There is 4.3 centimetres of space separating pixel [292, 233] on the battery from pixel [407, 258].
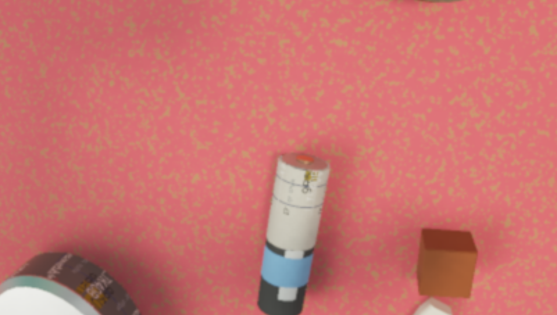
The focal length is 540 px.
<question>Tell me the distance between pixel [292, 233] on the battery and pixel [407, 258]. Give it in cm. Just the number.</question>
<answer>4.3</answer>
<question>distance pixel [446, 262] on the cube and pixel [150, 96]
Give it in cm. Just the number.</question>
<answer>11</answer>
